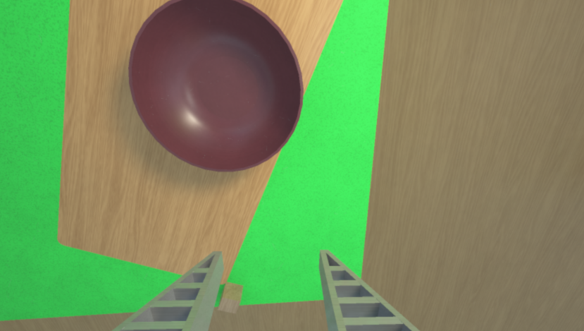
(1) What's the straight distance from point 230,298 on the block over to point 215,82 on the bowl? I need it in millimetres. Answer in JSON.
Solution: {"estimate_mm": 335}
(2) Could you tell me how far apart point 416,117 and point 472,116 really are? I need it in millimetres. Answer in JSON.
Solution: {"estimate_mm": 267}
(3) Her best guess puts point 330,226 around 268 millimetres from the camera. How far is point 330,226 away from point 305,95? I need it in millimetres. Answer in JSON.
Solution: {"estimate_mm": 206}
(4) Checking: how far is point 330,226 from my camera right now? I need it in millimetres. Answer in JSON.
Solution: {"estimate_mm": 385}
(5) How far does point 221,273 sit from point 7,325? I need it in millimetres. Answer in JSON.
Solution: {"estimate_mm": 2522}
